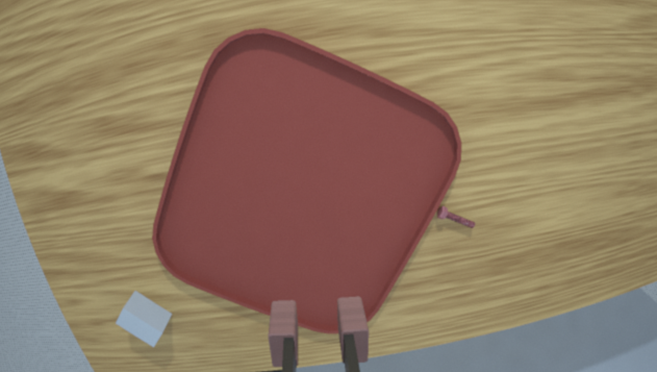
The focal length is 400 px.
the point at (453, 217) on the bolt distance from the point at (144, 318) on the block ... 27.9 centimetres
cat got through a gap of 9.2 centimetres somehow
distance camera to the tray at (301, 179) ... 30.3 centimetres
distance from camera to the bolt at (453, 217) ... 31.2 centimetres
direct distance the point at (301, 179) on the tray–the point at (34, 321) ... 186.4 centimetres
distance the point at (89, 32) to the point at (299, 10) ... 16.9 centimetres
